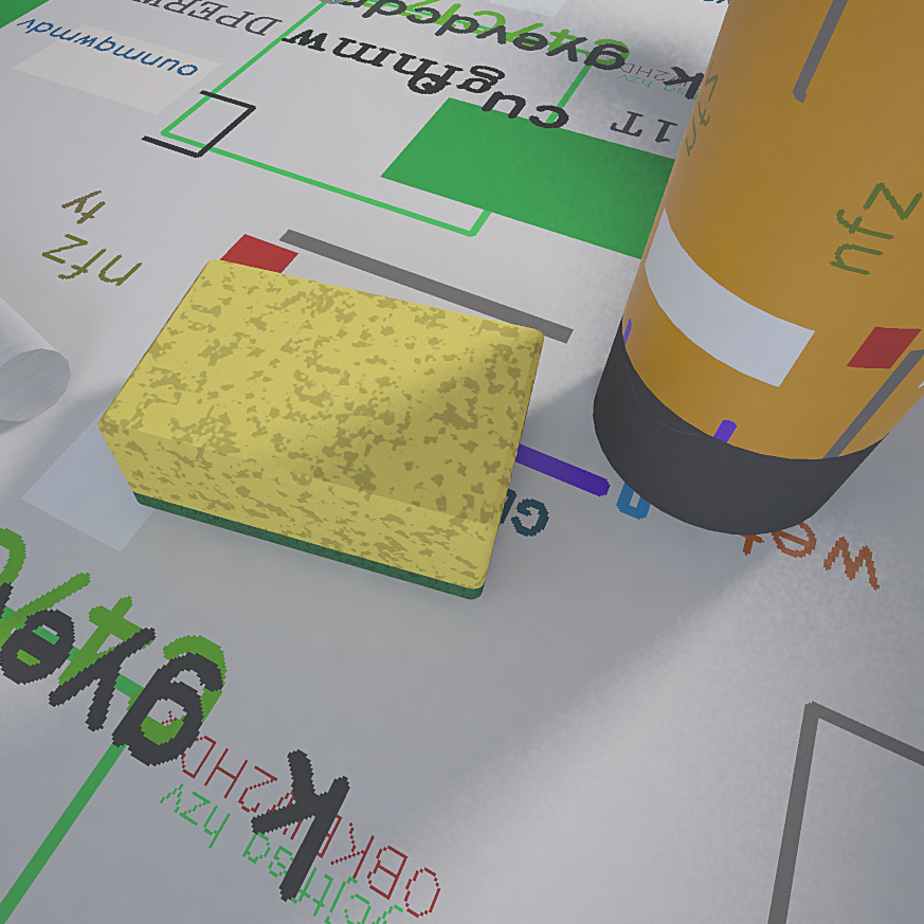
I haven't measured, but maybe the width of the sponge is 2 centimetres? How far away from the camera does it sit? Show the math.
Physical size ≈ 10.4 cm
Opposite edges: (133, 372), (513, 467)
Size in pixels = sqrt((513 - 133)^2 + (467 - 372)^2) = 392 px
Focal length ≈ 750 px
Distance from the camera = focal length * physical size / size in pixels = 750 * 10.4 / 392 = 19.9 cm
